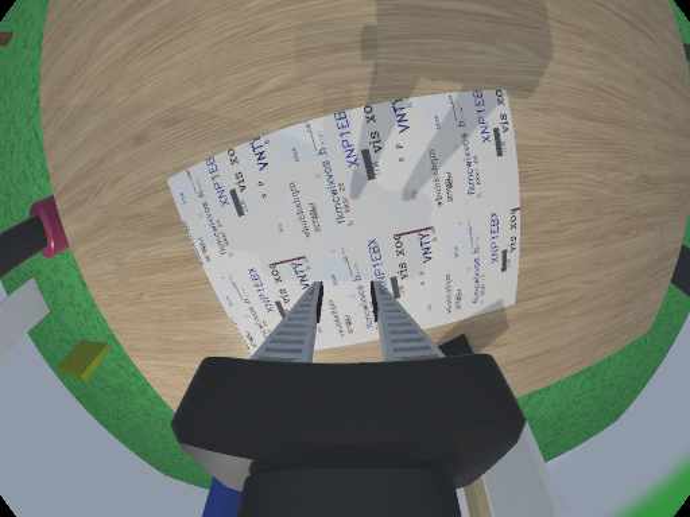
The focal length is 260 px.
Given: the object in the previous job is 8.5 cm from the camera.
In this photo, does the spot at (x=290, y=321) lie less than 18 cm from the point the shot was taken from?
yes
